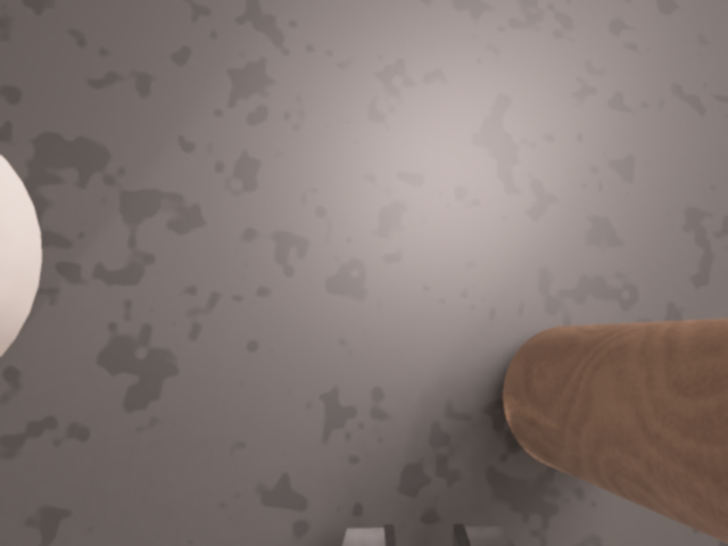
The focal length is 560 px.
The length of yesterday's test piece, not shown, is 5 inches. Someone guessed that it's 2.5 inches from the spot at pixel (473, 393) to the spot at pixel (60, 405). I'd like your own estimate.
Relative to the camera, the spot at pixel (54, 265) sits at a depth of 3.7 inches.
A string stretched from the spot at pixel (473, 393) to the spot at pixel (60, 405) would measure 2.8 inches.
